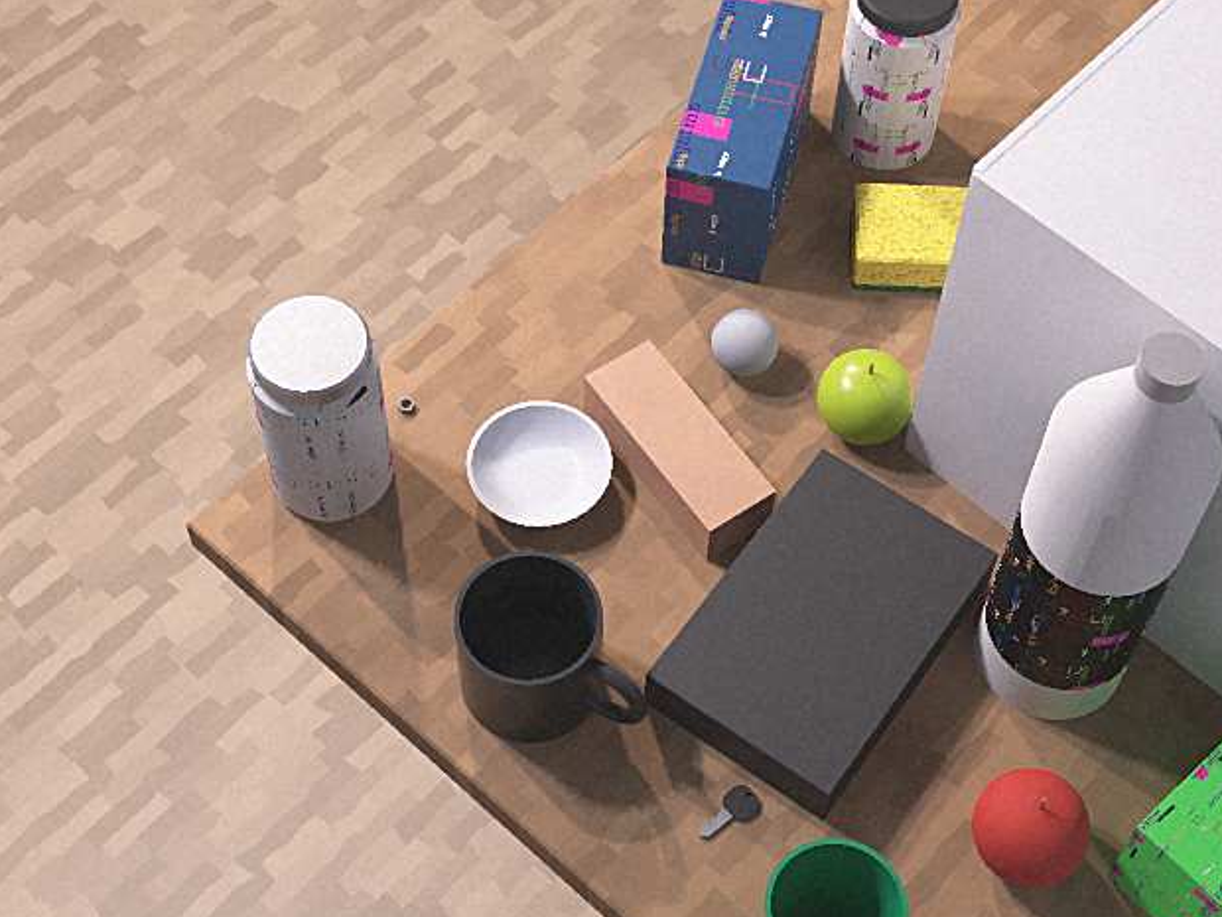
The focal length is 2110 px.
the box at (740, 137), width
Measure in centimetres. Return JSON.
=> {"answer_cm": 7}
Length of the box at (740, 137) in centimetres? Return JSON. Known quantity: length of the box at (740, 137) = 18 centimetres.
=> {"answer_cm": 18}
